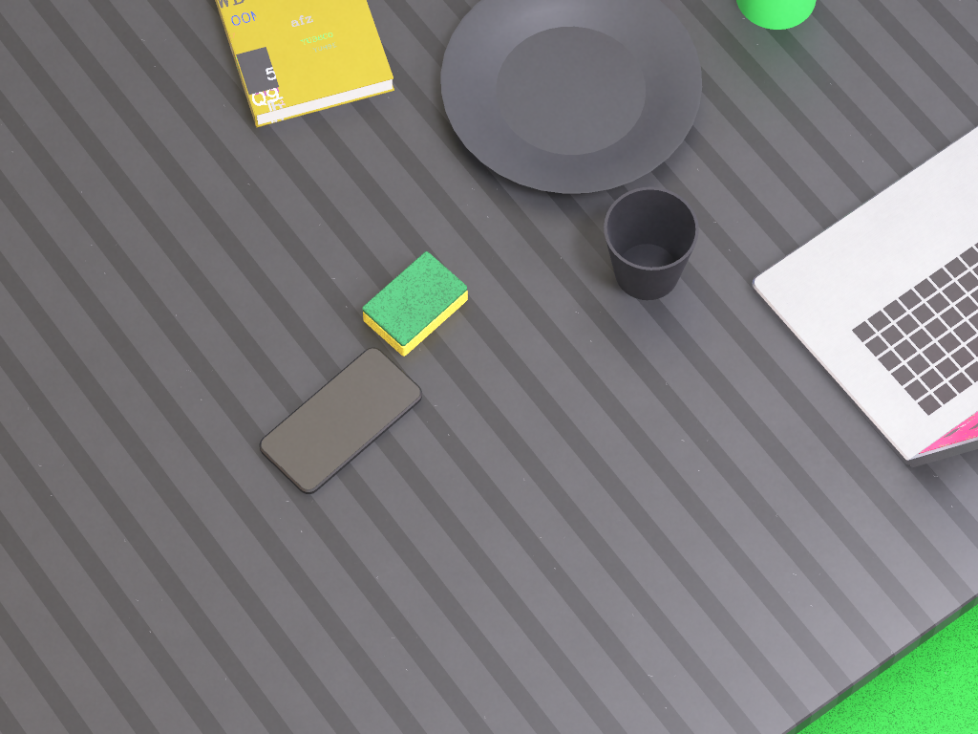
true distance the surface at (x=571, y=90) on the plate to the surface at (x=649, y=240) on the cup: 0.19 m
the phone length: 0.15 m
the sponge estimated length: 0.09 m
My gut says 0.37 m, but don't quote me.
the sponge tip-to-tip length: 0.09 m
